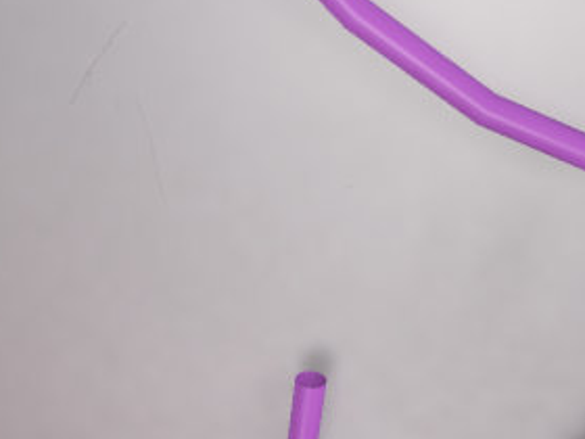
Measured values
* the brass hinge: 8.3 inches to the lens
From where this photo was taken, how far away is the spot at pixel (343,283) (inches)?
7.2 inches

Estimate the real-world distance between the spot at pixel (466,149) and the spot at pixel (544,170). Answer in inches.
0.6 inches

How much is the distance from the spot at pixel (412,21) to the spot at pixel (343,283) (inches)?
2 inches

